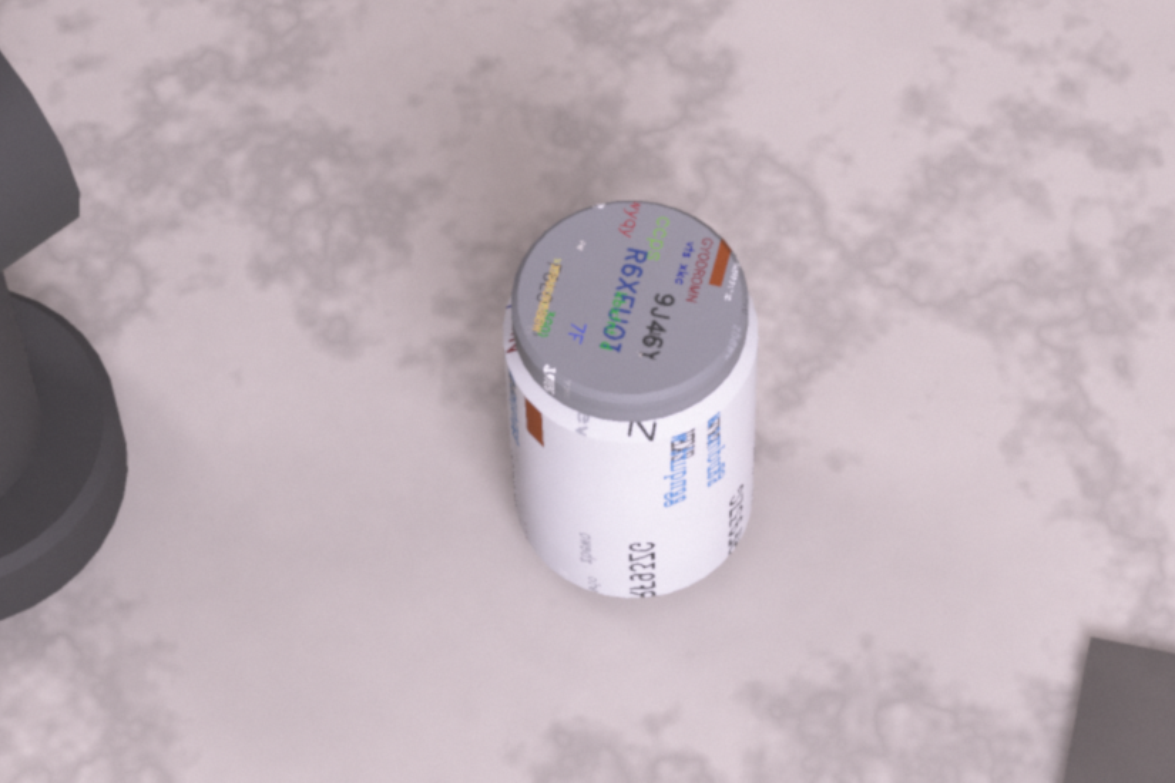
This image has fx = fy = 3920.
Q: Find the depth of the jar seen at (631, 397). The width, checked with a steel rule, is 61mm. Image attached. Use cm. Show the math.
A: Real size = 6.1 cm (your figure)
Edges: (507, 399), (755, 399)
Size in the image = 755 - 507 = 248 px
Distance = focal length · real size / size in the image = 3920 · 6.1 / 248 = 96.4 cm
